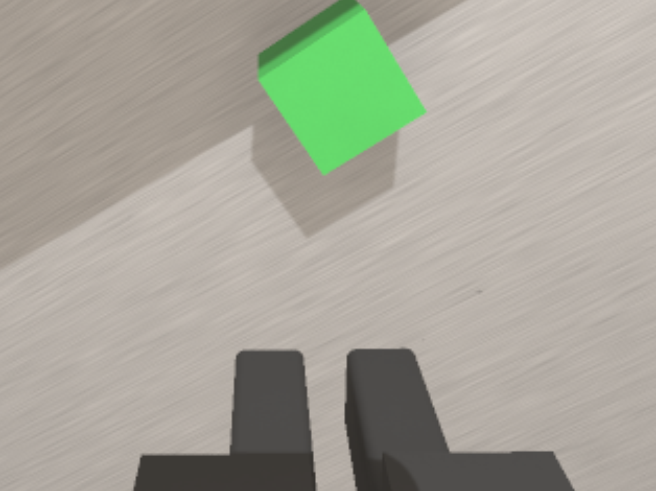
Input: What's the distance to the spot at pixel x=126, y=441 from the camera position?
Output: approx. 276 millimeters
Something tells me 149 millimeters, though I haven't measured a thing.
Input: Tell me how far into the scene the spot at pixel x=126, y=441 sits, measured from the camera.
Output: approx. 276 millimeters
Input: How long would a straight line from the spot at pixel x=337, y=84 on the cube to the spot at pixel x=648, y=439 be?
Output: approx. 201 millimeters
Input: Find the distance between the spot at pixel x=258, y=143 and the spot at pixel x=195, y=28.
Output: approx. 41 millimeters
